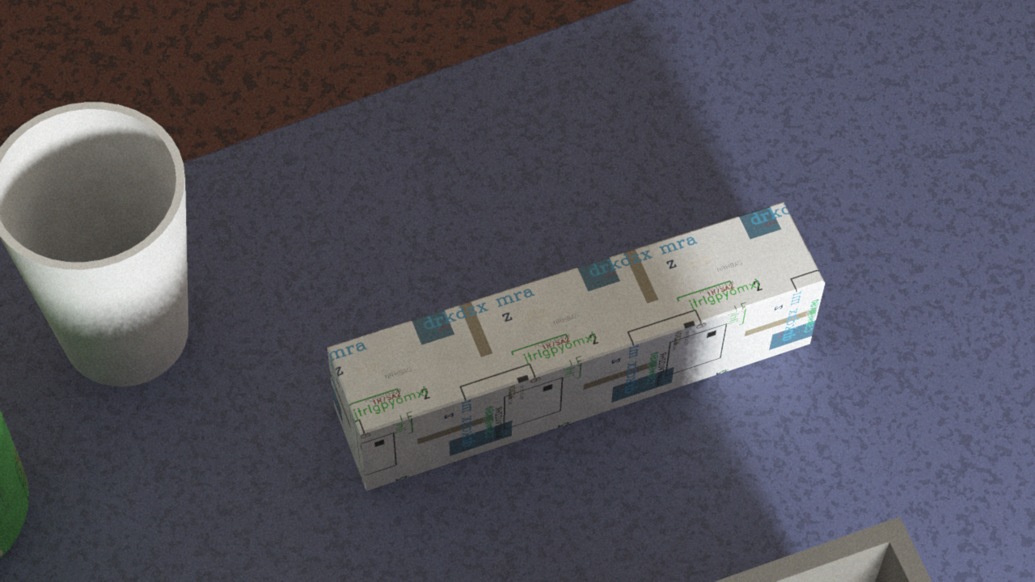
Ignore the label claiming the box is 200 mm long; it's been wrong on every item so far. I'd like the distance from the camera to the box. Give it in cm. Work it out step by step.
Real size ~ 18.4 cm
Edges: (341, 421), (814, 264)
Apparent size = sqrt((814 - 341)**2 + (421 - 264)**2) = 498 px
Focal length ~ 2360 px
Distance from the camera = focal length * real size / apparent size = 2360 * 18.4 / 498 = 87.2 cm
